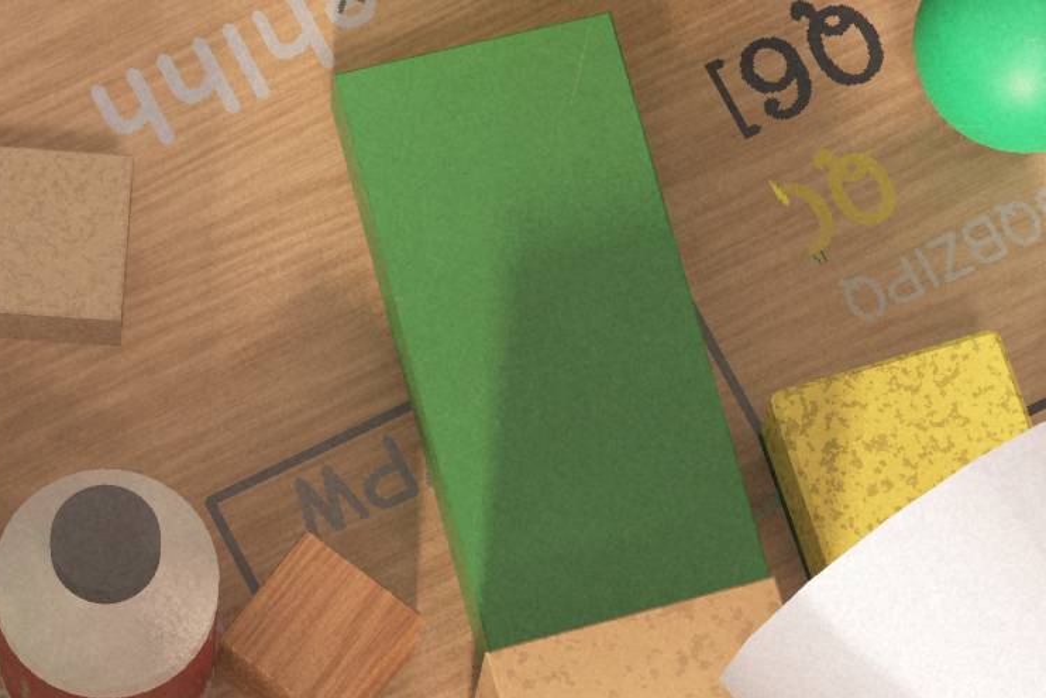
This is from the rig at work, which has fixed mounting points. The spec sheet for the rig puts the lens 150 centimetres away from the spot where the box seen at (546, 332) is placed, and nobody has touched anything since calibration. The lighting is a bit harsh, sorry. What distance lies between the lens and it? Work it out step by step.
Distance from the camera ≈ 150.0 cm (your figure)
Answer: 150.0 cm
